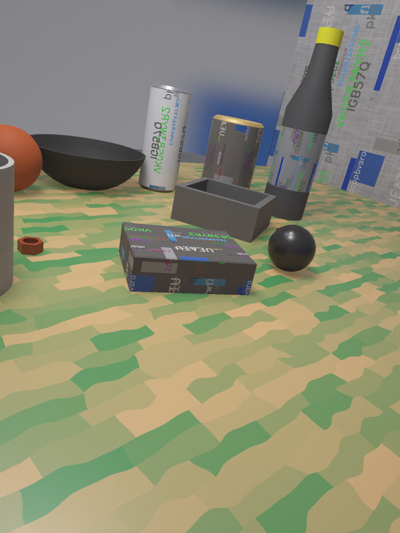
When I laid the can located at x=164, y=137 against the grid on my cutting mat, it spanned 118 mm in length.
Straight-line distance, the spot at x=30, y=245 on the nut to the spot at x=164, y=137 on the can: 251 mm.
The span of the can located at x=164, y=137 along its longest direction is 118 mm.
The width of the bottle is 52 mm.
